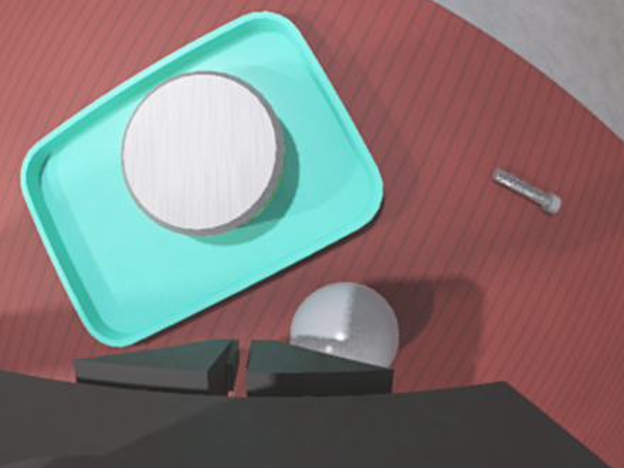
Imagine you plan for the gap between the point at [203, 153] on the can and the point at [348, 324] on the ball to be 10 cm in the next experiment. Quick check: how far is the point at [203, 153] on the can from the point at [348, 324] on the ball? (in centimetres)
10.5 centimeters
